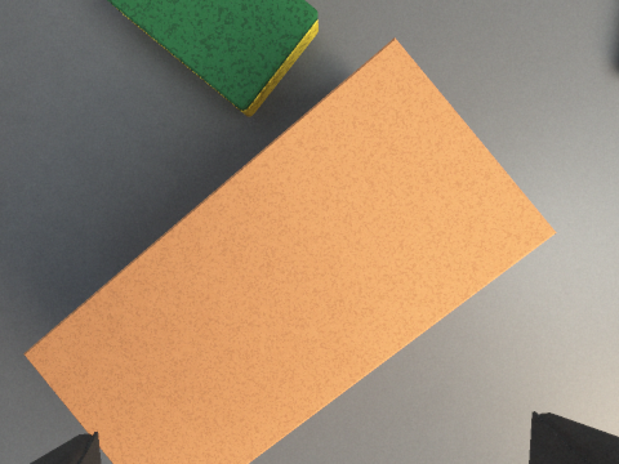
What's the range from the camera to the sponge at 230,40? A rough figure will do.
23 cm
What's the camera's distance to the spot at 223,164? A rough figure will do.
27 cm
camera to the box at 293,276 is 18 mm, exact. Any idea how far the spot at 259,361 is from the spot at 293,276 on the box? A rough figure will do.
3 cm
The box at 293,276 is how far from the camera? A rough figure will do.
About 18 cm, going by the photo. Is 18 mm a typo?
